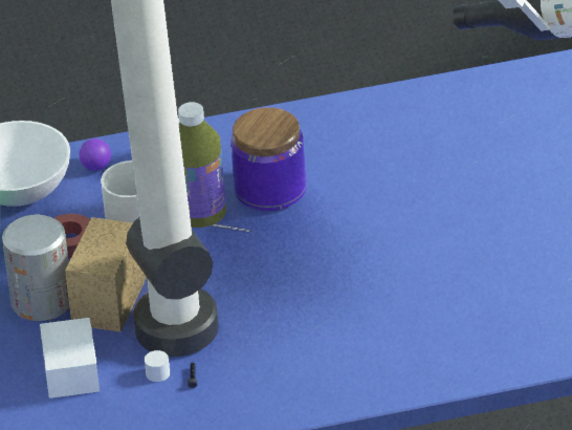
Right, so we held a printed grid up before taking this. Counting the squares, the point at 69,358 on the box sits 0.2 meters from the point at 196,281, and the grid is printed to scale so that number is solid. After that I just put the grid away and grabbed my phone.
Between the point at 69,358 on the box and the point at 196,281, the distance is 0.2 meters.
